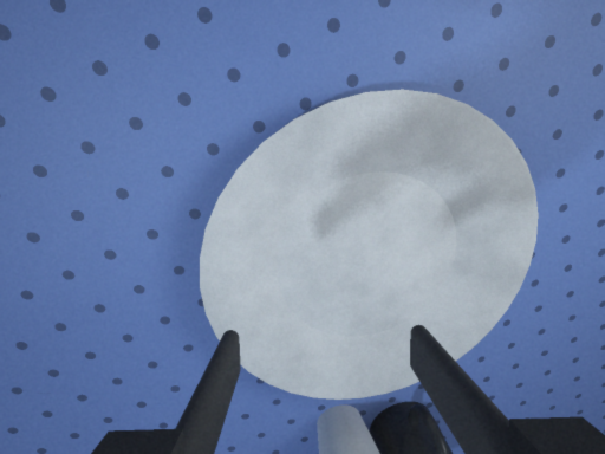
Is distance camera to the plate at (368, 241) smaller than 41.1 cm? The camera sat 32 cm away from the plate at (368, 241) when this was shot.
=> Yes.
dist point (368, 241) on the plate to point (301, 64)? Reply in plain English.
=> 16.5 cm
